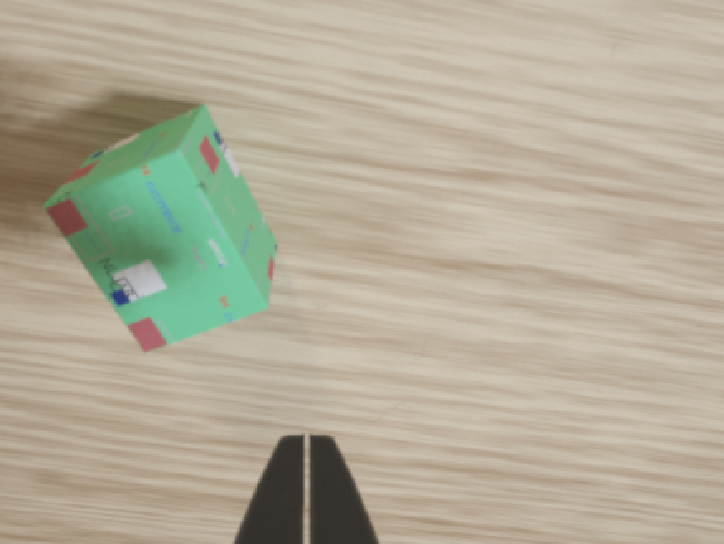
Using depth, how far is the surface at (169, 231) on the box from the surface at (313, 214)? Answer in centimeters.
7 cm.
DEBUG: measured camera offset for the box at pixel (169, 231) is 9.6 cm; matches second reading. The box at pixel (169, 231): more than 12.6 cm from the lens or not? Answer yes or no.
No.
